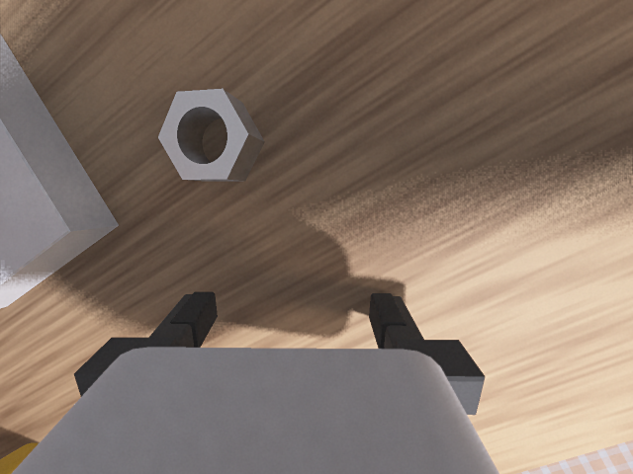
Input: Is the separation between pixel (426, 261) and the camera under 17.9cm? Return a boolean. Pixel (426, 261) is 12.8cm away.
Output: True
